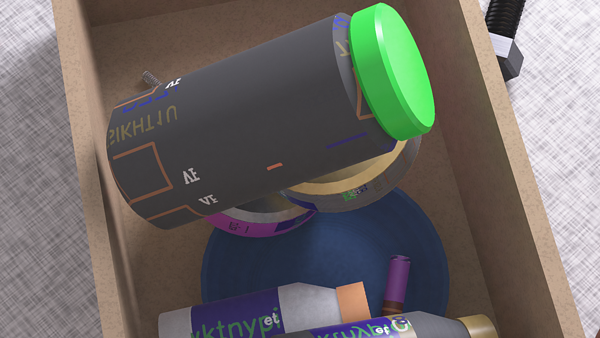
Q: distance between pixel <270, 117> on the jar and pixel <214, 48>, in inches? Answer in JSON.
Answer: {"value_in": 8.4}
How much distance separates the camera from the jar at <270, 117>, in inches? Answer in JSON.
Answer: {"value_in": 20.5}
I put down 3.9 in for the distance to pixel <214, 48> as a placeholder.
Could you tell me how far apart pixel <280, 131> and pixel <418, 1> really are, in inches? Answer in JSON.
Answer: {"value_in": 8.1}
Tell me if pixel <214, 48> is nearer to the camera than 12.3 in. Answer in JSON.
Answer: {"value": false}
